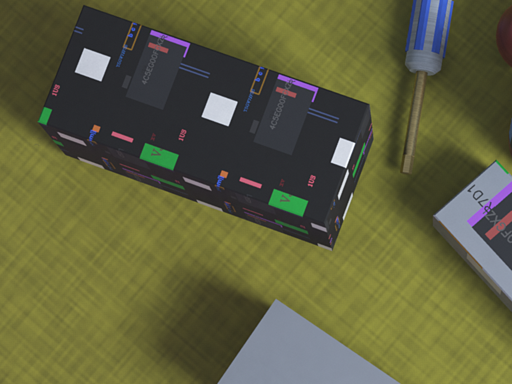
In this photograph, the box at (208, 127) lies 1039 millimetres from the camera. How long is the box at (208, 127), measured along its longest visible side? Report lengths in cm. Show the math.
Distance from the camera = 103.9 cm (from the question)
Edges: (57, 71), (358, 180)
Size in pixels = √((358 - 57)² + (180 - 71)²) = 320 px
Focal length ≈ 2230 px
Actual size = distance from the camera · size in pixels / focal length = 103.9 · 320 / 2230 = 14.9 cm
